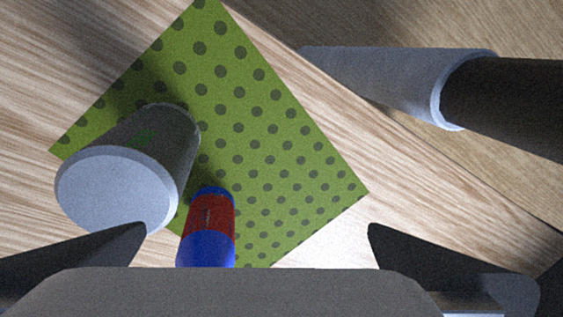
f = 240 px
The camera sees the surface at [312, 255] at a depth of 14.3 in.
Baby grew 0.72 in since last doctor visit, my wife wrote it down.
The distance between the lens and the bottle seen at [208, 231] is 8.6 in.
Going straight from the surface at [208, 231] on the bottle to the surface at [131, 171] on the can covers 4 in.
